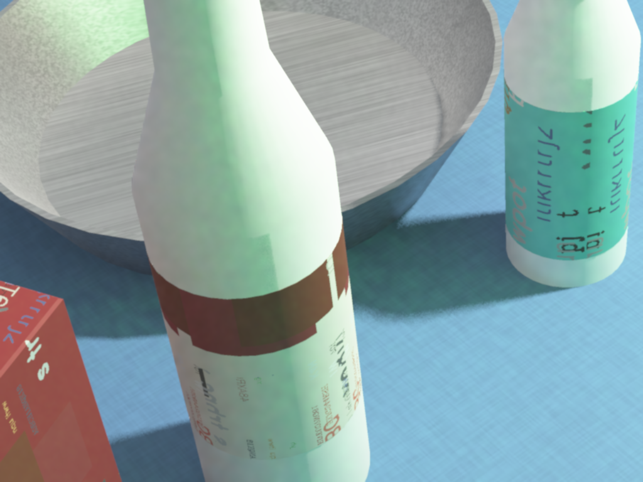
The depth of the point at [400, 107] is 64.1 centimeters.
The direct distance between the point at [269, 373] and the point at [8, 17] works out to 30.2 centimeters.
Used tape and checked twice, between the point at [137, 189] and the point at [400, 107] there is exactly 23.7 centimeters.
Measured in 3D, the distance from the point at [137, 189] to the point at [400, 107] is 23.7 centimeters.
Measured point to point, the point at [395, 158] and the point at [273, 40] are 10.3 centimeters apart.
